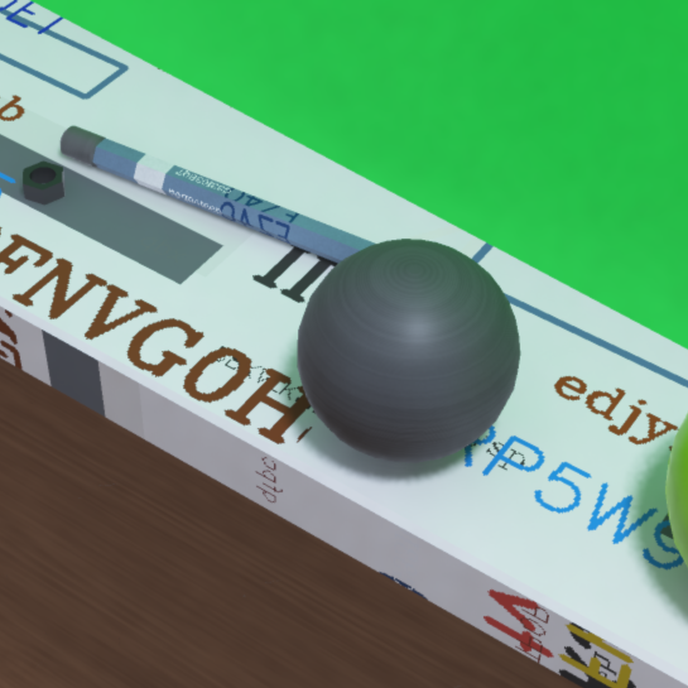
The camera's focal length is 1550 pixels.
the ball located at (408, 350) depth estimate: 0.397 metres.
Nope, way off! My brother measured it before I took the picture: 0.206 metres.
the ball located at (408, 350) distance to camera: 0.206 metres.
